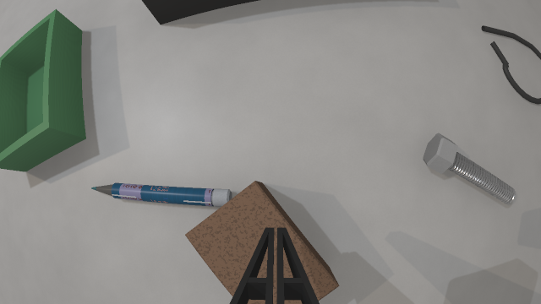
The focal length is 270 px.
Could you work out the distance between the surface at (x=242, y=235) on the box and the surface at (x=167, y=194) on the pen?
5.5 cm
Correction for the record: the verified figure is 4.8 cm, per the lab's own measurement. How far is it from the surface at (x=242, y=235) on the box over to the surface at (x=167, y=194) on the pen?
4.8 cm
